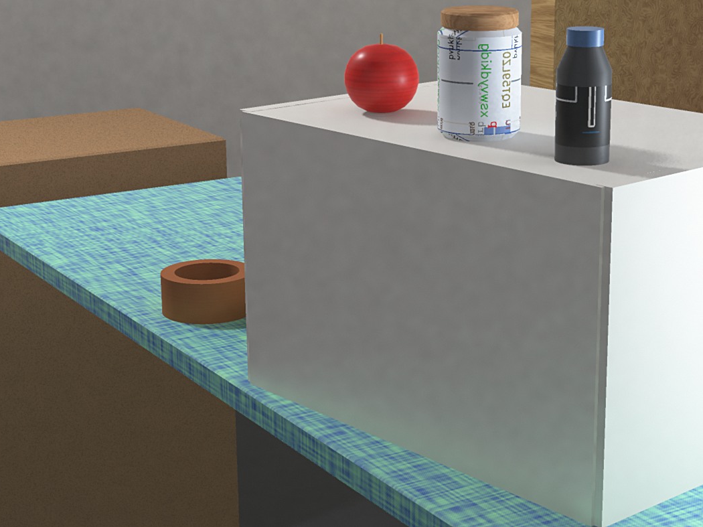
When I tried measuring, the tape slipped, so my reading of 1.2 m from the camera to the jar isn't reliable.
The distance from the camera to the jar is 1.3 m.
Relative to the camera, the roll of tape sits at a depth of 1.8 m.
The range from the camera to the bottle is 1.3 m.
